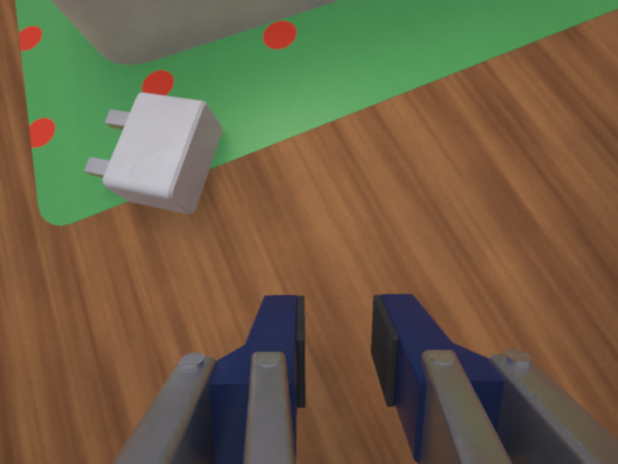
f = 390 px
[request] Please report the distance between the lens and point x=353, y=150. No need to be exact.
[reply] ~15 cm
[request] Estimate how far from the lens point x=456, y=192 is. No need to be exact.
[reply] ~14 cm
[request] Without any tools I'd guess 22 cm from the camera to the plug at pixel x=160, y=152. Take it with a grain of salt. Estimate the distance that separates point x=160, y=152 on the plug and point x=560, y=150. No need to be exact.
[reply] ~14 cm
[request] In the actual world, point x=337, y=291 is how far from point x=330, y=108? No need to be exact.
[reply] ~7 cm
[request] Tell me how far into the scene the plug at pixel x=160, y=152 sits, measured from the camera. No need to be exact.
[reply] ~14 cm
